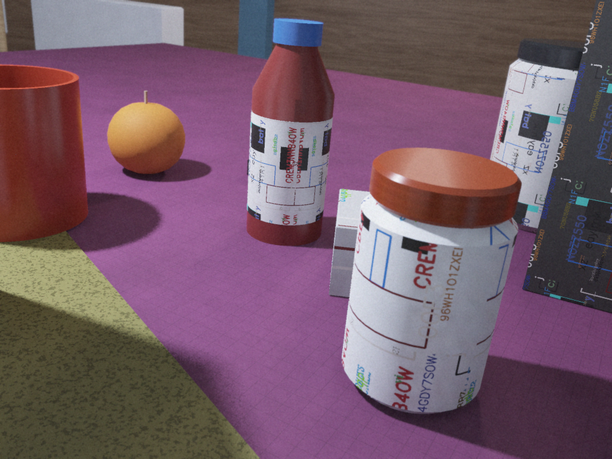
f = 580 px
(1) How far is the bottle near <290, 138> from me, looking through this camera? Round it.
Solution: ~36 centimeters
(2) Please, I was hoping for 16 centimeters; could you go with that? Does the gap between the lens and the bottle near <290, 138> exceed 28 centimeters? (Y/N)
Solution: Y
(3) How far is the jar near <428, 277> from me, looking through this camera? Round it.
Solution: ~21 centimeters
